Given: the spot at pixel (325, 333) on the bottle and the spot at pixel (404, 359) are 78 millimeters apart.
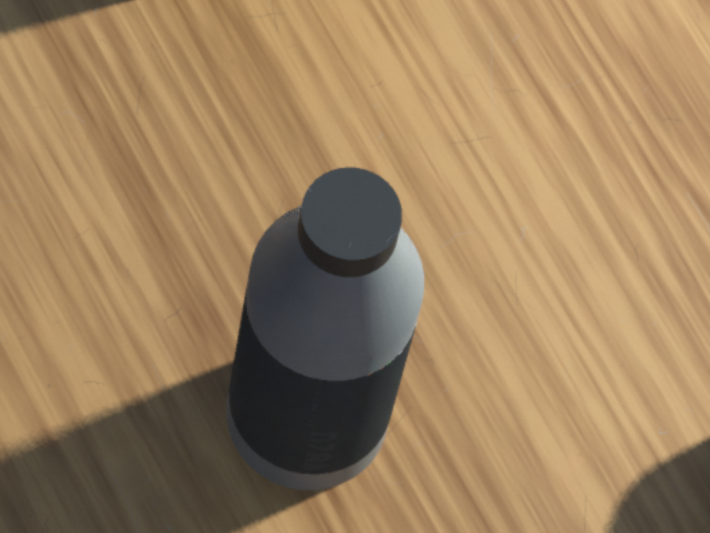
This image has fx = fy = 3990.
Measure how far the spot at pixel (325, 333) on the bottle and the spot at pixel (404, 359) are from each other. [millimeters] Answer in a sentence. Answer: The answer is 78 millimeters.
